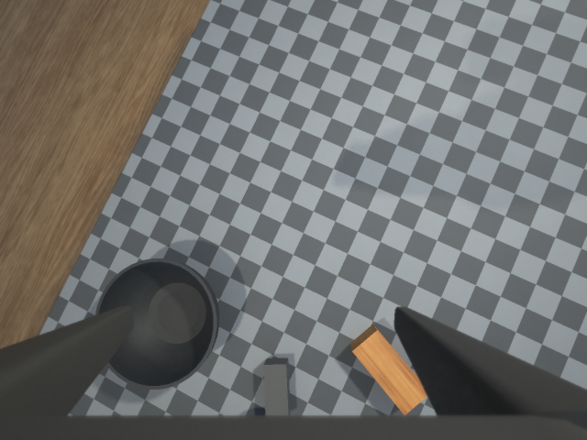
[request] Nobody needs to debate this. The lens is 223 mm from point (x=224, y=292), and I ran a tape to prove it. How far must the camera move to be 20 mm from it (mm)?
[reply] 203 mm
